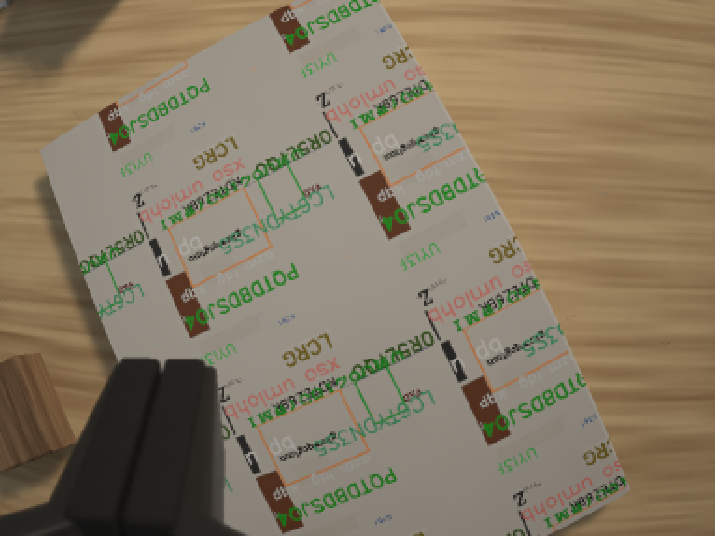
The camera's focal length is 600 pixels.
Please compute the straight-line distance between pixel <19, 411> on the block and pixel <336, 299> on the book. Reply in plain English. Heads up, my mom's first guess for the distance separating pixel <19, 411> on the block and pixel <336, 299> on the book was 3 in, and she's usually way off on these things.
They're about 5 in apart.

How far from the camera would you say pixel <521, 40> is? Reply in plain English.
About 8.1 in.

